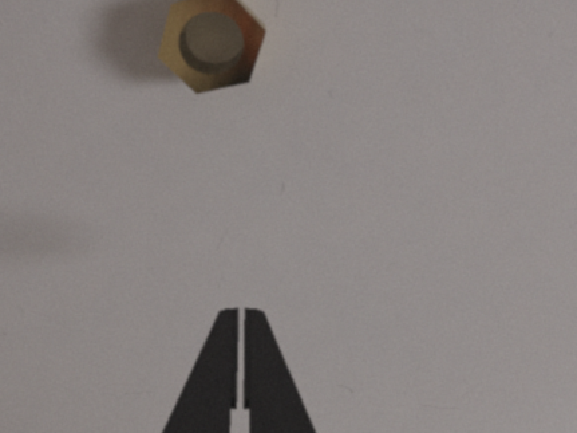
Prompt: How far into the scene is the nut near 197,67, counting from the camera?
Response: 0.082 m

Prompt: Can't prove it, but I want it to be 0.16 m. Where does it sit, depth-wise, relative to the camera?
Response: 0.082 m

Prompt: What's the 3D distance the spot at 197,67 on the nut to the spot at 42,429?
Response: 0.204 m

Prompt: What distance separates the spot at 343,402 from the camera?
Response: 0.166 m

